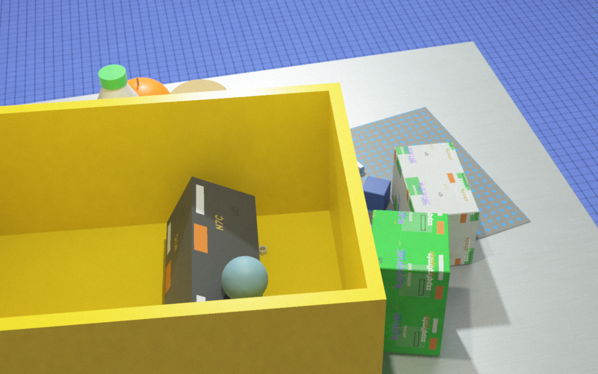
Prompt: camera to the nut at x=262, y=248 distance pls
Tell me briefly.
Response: Approximately 0.994 metres.

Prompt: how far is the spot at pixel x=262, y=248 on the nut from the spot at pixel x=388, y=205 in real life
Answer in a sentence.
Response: My estimate is 0.16 metres.

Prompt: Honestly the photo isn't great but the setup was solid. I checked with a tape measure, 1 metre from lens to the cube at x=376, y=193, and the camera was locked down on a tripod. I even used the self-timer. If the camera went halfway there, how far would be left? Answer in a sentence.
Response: It works out to 0.5 metres.

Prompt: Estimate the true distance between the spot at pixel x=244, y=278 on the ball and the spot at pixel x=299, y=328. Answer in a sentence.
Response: It comes to 0.099 metres.

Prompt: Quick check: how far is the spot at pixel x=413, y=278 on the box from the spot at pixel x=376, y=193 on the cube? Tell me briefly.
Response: Straight line: 0.215 metres.

